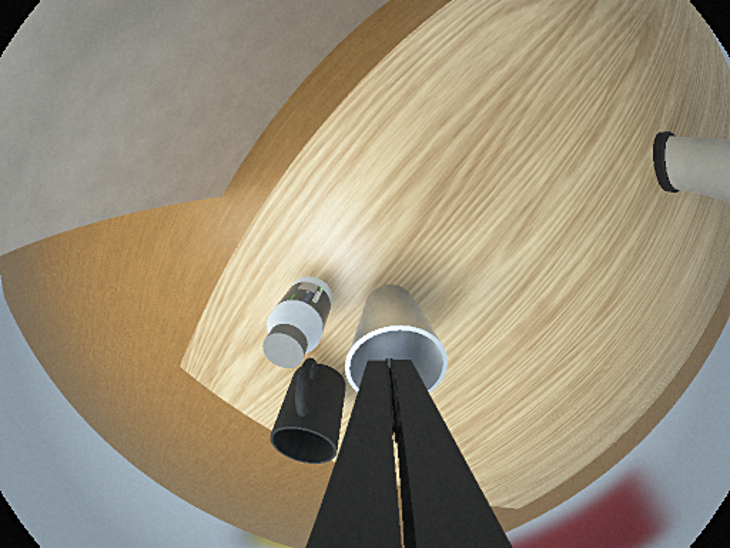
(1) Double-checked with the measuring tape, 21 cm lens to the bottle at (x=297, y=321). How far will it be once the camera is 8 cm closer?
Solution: 13 cm
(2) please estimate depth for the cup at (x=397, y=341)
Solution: About 27.8 cm
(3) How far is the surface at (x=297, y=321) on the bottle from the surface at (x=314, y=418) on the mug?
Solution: About 11.5 cm
